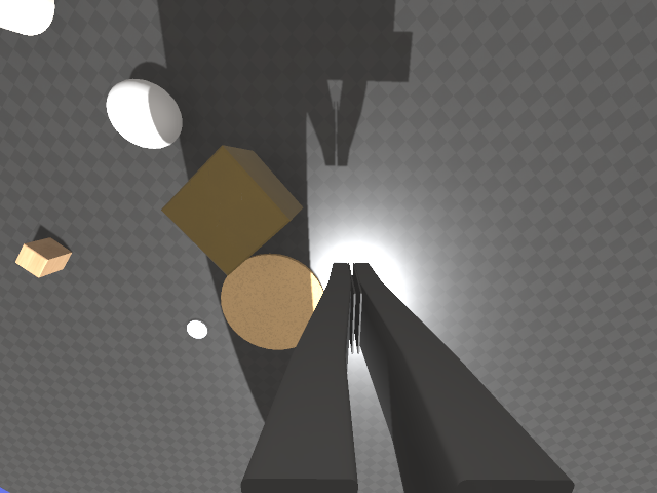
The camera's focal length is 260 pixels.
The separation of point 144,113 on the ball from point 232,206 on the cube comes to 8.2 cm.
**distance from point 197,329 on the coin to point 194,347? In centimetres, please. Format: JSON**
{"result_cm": 2.4}

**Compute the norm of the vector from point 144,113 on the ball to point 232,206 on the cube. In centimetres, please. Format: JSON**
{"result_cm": 8.2}

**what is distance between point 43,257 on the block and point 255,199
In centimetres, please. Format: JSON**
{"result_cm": 20.5}

